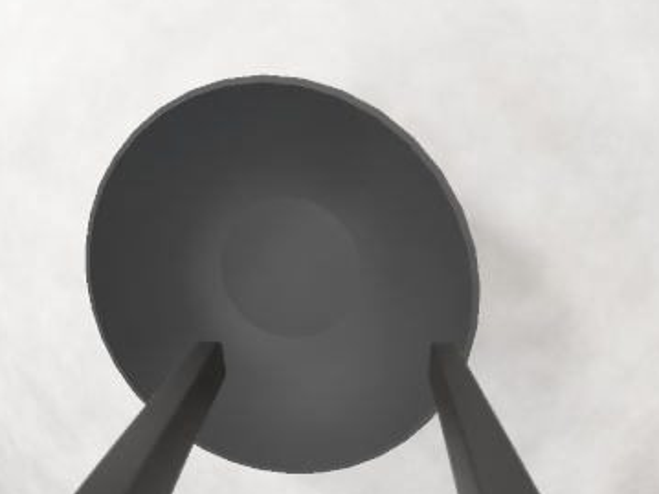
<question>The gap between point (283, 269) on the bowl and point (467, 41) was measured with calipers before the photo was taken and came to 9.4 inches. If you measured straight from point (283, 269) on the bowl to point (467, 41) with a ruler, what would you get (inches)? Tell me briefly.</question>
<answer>You said it's 9.4 inches.</answer>
